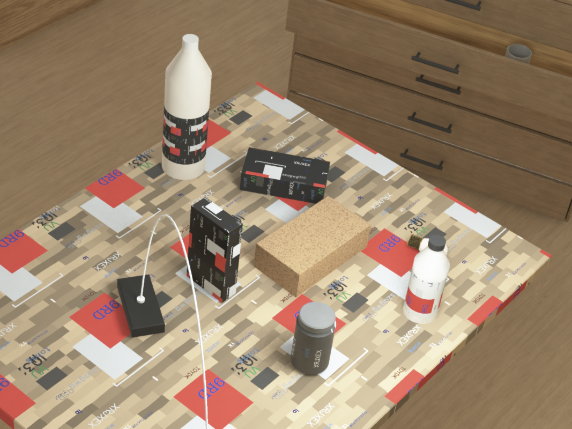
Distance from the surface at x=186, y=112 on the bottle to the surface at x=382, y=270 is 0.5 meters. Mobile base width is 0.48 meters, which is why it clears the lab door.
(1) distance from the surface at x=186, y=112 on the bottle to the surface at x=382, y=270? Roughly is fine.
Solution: 0.5 meters
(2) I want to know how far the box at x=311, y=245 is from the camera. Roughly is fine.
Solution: 2.4 meters
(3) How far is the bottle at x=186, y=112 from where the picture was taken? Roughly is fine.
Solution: 2.5 meters
